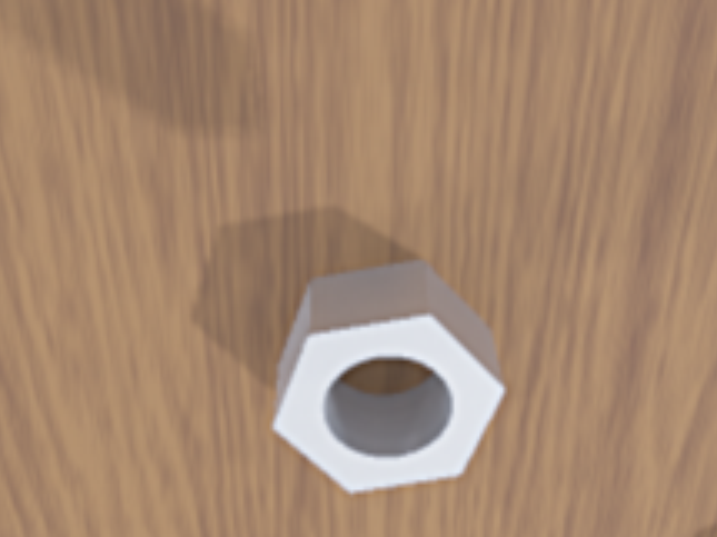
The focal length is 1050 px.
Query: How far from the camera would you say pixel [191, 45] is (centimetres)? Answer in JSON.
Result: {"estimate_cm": 15.3}
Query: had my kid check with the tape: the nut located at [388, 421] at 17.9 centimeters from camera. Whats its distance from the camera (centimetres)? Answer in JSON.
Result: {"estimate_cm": 17.9}
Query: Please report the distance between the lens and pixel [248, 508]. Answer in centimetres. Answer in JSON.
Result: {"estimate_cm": 19.9}
